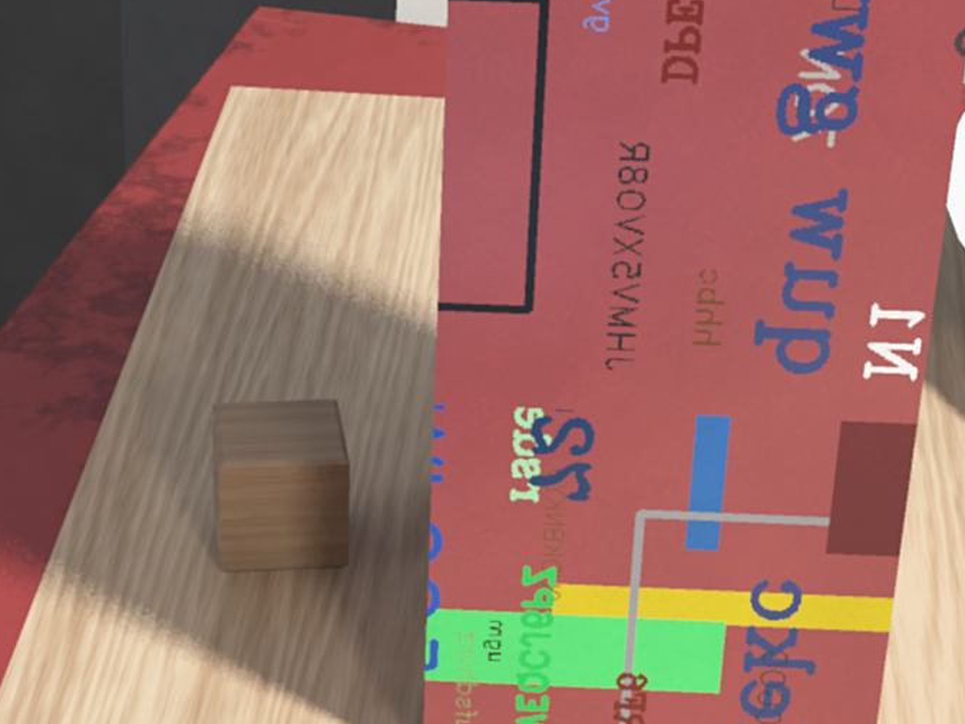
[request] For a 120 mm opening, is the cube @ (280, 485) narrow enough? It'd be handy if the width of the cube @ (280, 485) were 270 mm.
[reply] Yes.
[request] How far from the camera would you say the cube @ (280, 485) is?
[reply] 449 mm, roughly.
